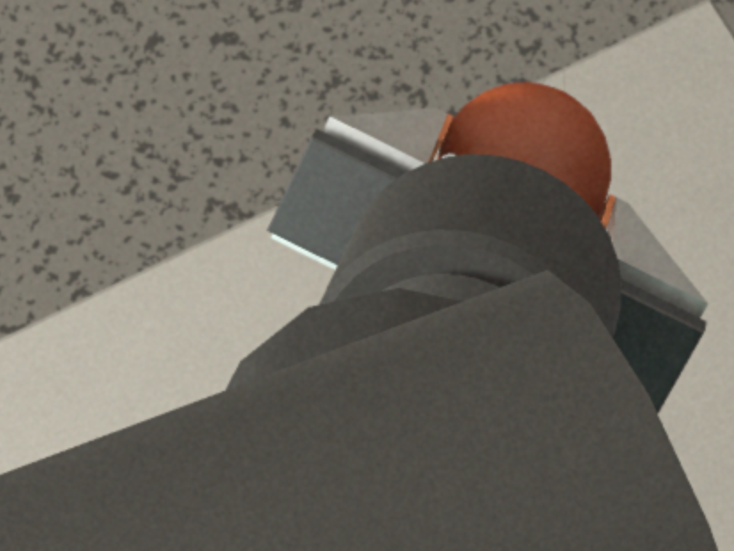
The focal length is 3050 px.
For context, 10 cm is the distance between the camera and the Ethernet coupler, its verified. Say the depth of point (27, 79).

170 cm

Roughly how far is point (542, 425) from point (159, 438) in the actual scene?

6 cm

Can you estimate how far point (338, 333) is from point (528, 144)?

17 cm

